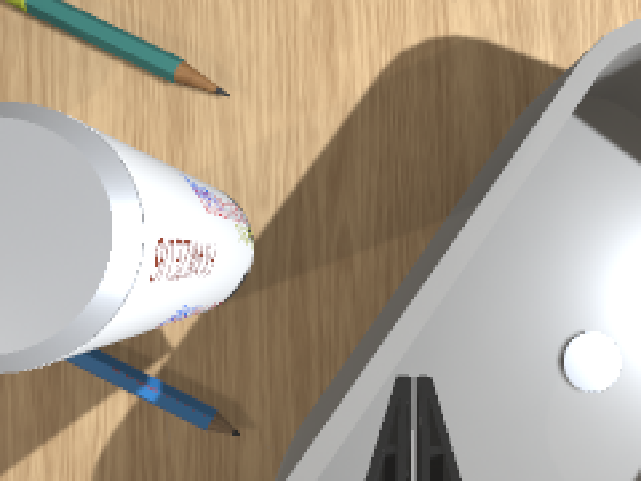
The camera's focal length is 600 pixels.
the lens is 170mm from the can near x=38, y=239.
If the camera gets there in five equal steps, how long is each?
34mm
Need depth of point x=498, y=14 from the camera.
346mm
